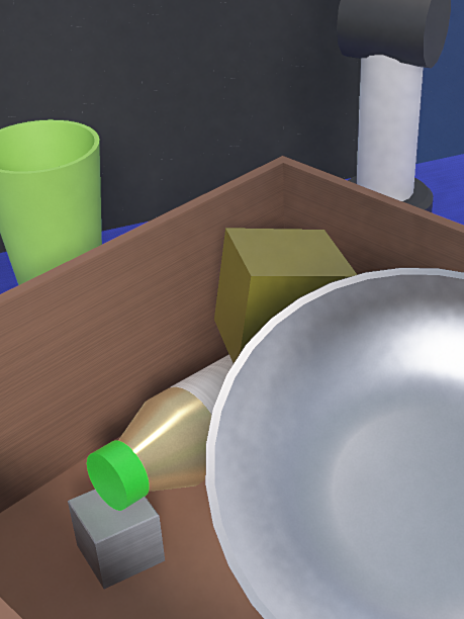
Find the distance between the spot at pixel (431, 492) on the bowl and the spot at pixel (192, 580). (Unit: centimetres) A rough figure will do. Approximately 15 centimeters.
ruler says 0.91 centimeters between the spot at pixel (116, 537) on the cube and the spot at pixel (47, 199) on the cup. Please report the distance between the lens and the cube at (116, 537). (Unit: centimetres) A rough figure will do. About 43 centimeters from the camera.
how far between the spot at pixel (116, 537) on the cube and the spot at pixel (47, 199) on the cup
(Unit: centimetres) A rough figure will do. It looks closer to 24 centimeters, so I'd double-check that 0.91 centimeters.
